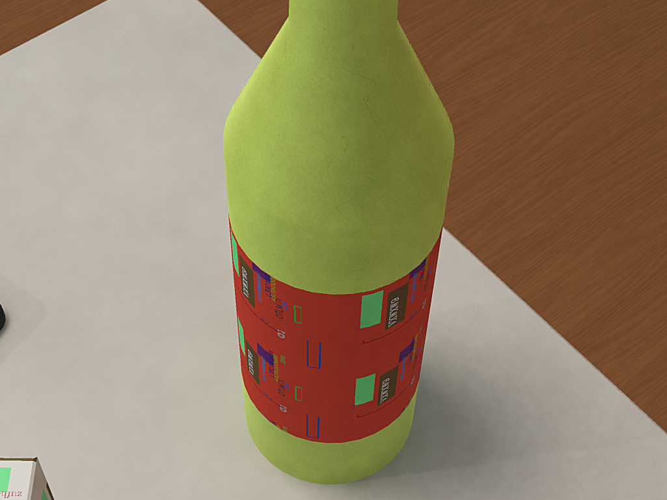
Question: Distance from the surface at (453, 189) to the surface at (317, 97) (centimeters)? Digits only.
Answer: 130.1

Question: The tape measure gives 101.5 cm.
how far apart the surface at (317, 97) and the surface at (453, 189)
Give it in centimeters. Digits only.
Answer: 101.5

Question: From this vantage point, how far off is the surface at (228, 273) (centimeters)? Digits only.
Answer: 46.4

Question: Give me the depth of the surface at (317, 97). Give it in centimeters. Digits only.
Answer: 27.9

